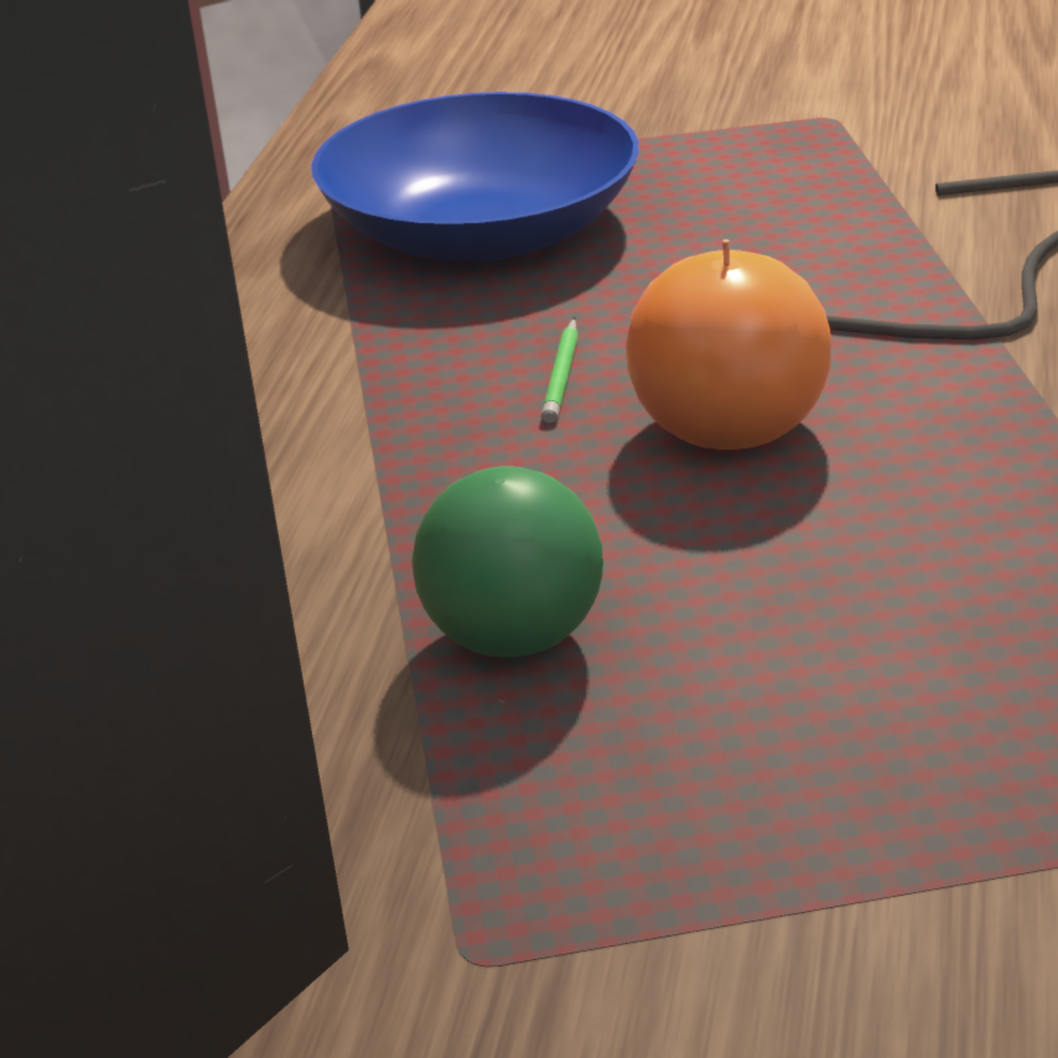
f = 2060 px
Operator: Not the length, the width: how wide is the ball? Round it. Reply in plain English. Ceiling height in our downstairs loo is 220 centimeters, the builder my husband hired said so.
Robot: Probably around 6 centimeters.
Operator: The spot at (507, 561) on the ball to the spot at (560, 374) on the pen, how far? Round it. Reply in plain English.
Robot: ~21 centimeters
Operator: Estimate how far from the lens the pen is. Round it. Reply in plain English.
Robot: The pen sits about 89 centimeters away.
